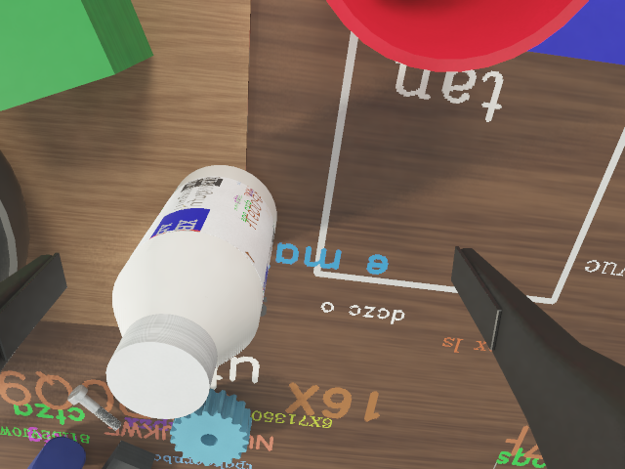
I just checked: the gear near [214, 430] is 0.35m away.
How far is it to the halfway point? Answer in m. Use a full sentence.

That would be 0.175m.

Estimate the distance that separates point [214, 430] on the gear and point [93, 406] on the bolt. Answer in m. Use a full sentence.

Point [214, 430] on the gear and point [93, 406] on the bolt are 0.09m apart.

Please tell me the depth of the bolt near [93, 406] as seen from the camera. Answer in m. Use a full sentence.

The camera sees the bolt near [93, 406] at a depth of 0.358m.

